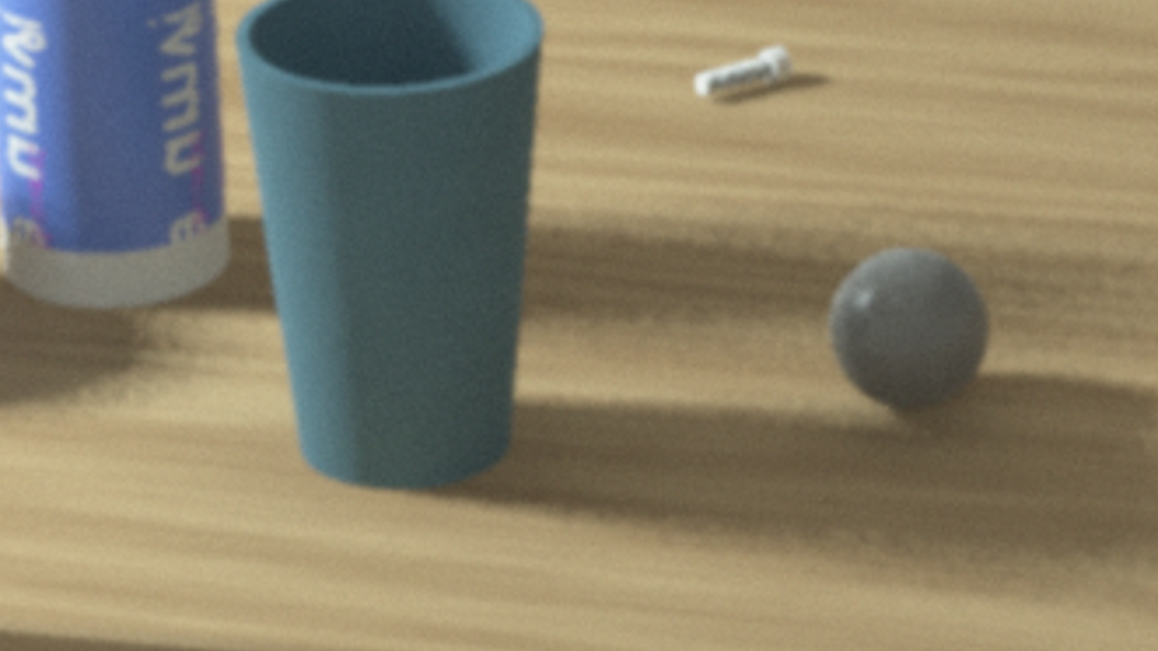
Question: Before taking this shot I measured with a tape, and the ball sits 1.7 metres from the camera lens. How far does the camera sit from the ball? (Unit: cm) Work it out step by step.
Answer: Distance ≈ 170.0 cm (your figure)
There's nothing to calculate: the depth is 170.0 cm.
